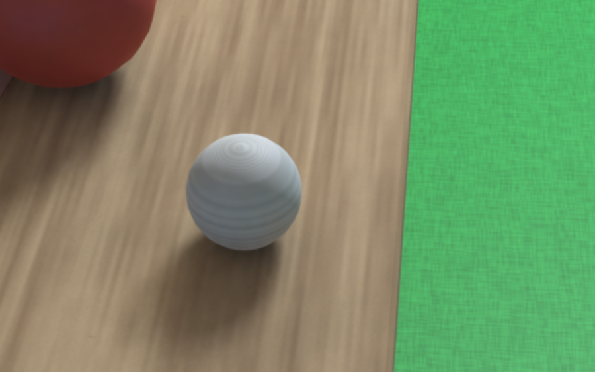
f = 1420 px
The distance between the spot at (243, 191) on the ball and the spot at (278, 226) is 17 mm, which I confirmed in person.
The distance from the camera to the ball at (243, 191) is 430 mm.
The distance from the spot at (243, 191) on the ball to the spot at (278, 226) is 17 mm.
